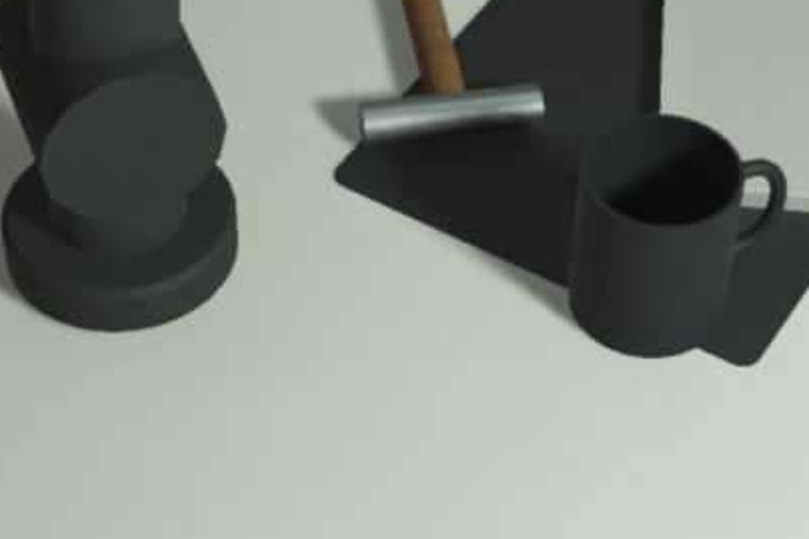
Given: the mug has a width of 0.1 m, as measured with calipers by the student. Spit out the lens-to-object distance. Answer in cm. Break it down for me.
Physical size ≈ 10.0 cm (your figure)
Edge pixels: (578, 192), (728, 276)
Size in the image = √((728 - 578)² + (276 - 192)²) = 172 px
Focal length ≈ 2390 px
Depth = focal length × physical size / size in the image = 2390 × 10.0 / 172 = 139.0 cm
